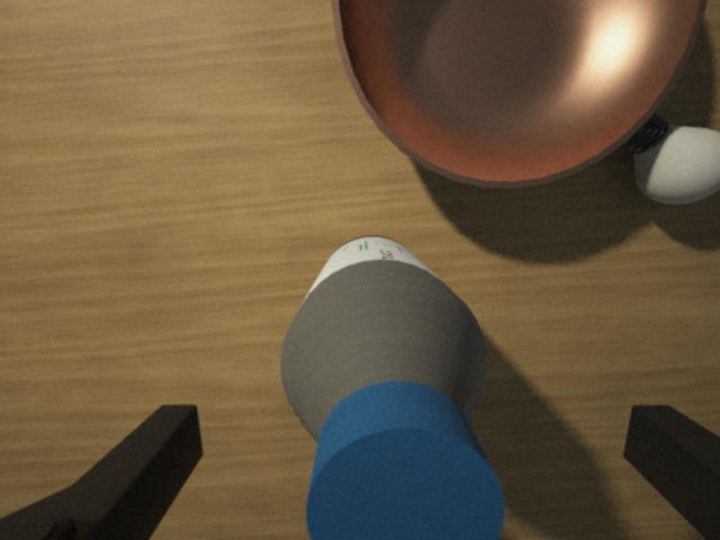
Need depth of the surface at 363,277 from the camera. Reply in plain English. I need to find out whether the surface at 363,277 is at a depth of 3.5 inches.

Close to 3.4 inches.

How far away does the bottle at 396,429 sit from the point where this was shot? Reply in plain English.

That's 1.9 inches.

